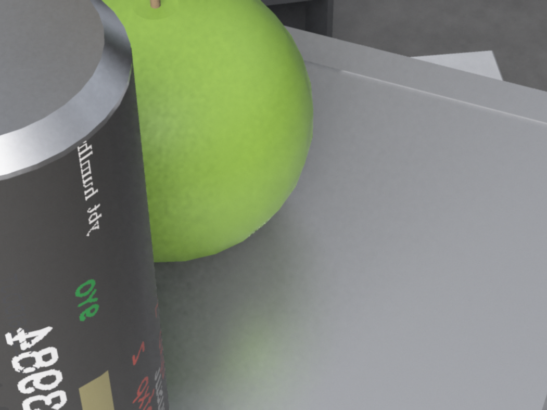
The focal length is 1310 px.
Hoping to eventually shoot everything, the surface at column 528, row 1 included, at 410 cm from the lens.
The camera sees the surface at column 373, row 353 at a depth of 33.2 cm.
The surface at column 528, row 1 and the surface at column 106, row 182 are 252.5 cm apart.
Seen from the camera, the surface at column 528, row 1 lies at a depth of 264.2 cm.
